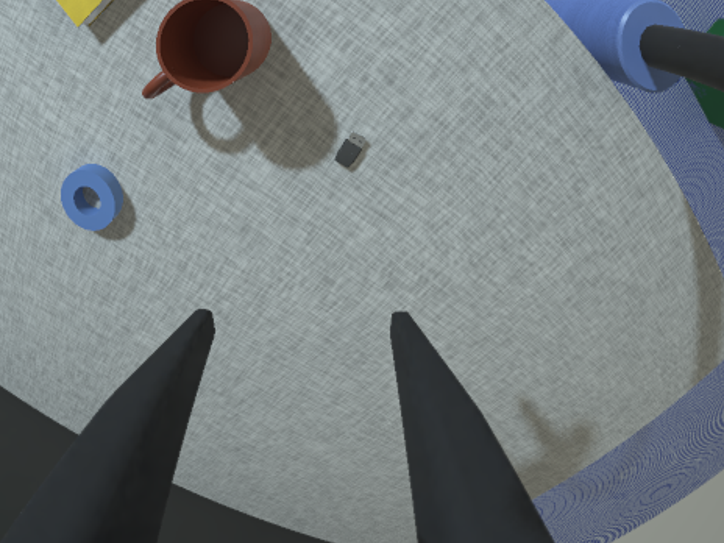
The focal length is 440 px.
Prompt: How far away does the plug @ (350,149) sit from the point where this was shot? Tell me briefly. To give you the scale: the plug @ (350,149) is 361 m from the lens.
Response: 361 m can't be right. It looks like about 361mm.

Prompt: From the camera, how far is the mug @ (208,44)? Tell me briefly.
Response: It's 308mm away.

